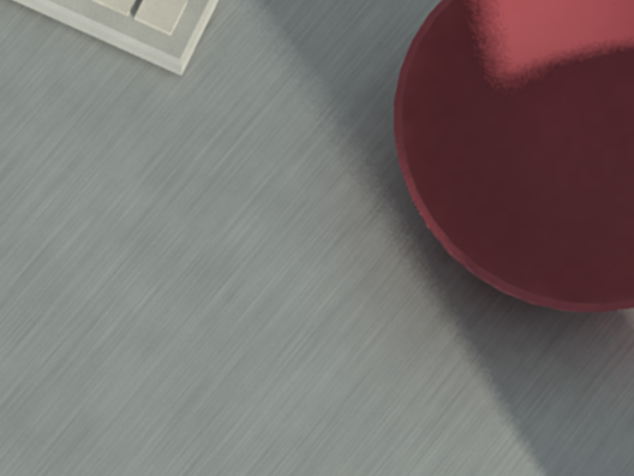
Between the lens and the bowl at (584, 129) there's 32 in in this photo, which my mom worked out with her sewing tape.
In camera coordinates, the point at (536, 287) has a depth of 30.7 in.
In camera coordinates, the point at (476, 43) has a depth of 31.6 in.
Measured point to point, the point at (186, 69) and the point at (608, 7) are 5.5 in apart.
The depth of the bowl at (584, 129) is 32 in.
